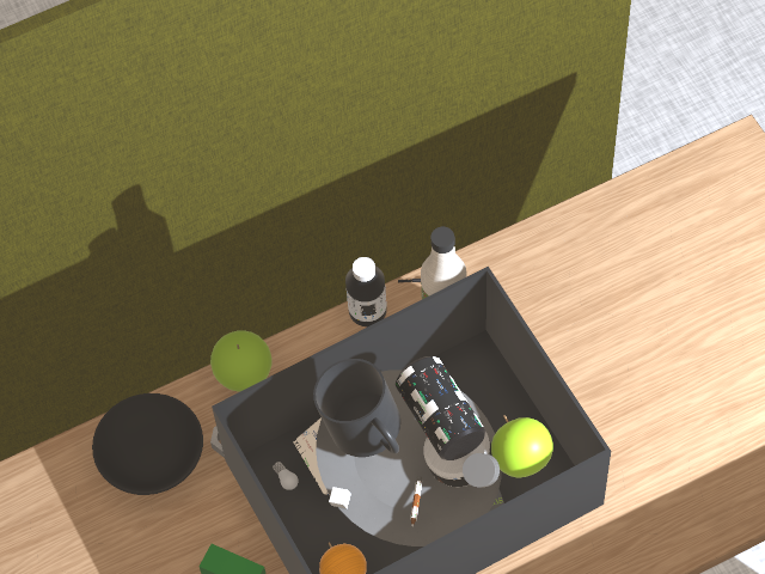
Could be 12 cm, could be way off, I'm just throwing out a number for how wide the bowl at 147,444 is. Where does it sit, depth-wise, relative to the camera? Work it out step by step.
Actual size ≈ 14.5 cm
Edges: (92, 444), (202, 444)
Size in the image = 202 − 92 = 110 px
Focal length ≈ 2150 px
Depth = focal length × actual size / size in the image = 2150 × 14.5 / 110 = 283.4 cm
